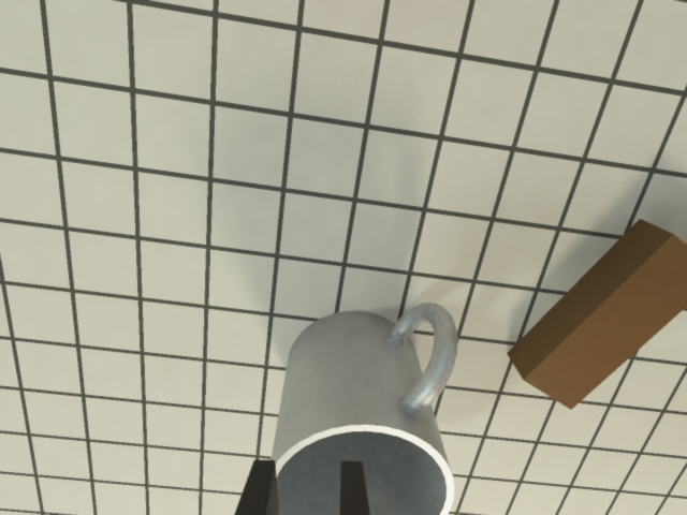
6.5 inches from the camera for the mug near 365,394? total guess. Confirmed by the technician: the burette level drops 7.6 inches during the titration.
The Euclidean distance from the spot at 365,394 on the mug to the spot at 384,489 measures 2.9 inches.
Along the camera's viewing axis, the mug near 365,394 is 7.1 inches out.
